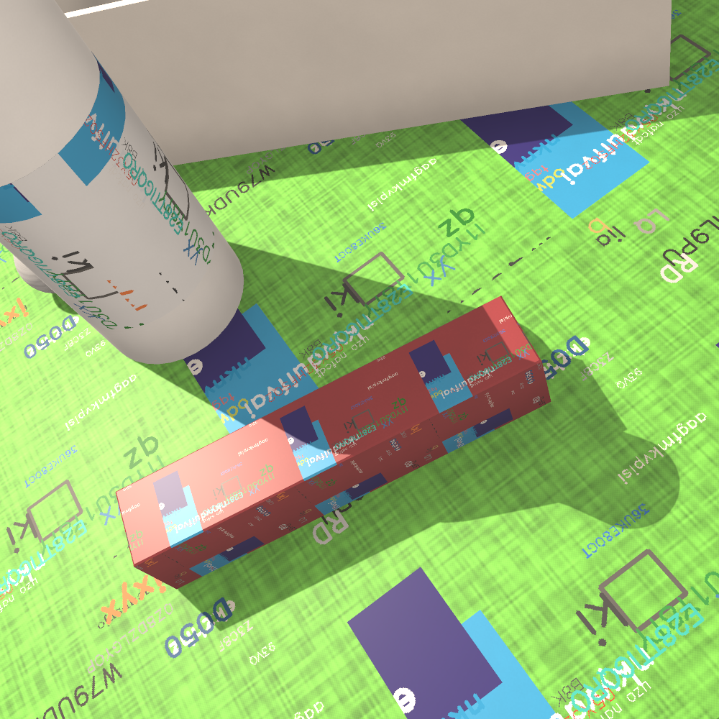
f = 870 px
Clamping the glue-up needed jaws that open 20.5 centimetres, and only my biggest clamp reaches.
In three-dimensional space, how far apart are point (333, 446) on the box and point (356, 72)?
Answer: 22 centimetres
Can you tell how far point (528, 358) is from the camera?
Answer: 37.6 centimetres
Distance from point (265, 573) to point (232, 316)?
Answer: 14.9 centimetres
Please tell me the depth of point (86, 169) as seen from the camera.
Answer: 36.8 centimetres
